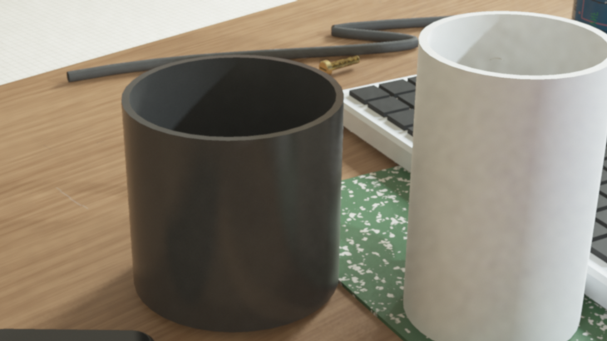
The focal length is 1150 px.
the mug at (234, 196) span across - 8.4 centimeters
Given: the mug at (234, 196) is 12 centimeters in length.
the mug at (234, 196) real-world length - 12 centimeters
